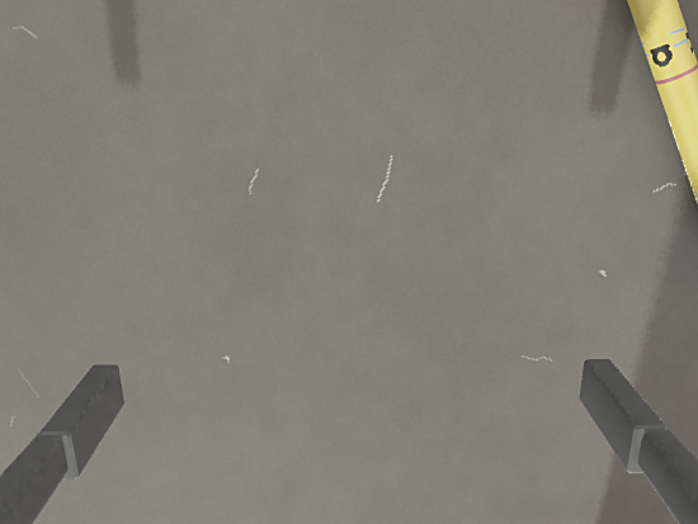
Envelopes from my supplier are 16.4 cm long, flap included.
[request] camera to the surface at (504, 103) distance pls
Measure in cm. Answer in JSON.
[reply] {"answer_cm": 15.3}
